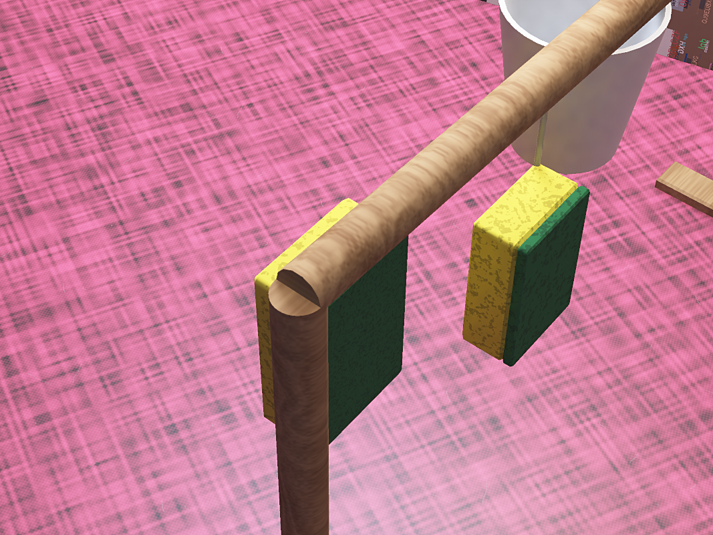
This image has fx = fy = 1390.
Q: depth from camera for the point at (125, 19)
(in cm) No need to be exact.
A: approximately 130 cm
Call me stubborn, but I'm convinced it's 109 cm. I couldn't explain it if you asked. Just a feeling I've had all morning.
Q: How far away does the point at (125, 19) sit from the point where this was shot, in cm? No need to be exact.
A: approximately 130 cm
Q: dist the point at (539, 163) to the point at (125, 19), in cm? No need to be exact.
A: approximately 70 cm
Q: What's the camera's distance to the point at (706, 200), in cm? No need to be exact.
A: approximately 113 cm
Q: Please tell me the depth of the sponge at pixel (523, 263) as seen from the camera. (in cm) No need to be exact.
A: approximately 66 cm
